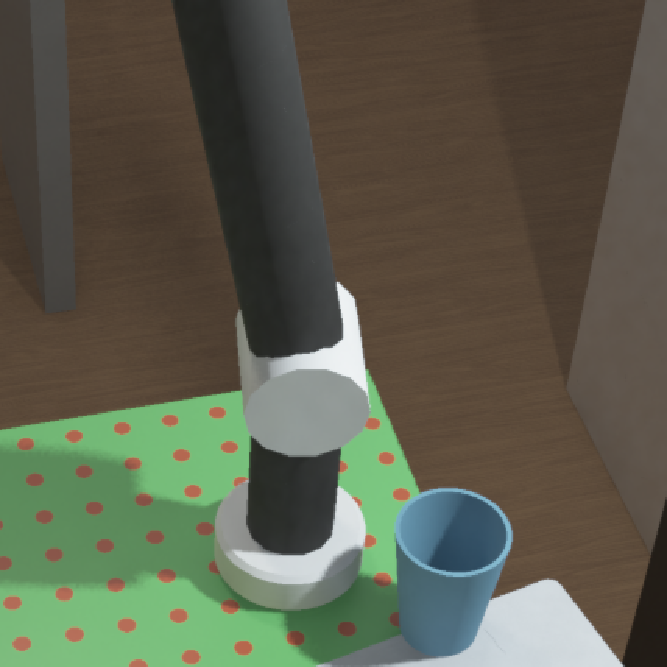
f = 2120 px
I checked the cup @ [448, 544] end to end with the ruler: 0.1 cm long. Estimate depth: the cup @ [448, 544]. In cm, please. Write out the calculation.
0.1 cm can't be right, so I'll go by the picture.
True span ≈ 10.7 cm
Edges: (411, 643), (468, 492)
Apparent span = √((468 - 411)² + (643 - 492)²) = 161 px
Depth = focal length · true span / apparent span = 2120 · 10.7 / 161 = 140.9 cm
